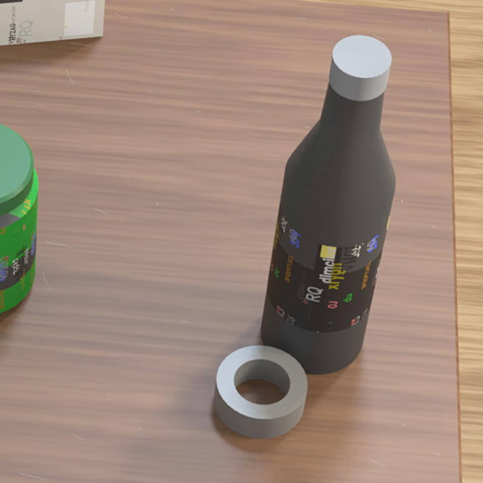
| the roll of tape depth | 1.34 m |
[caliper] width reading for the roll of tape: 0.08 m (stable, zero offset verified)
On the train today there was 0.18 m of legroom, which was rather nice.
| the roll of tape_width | 0.08 m |
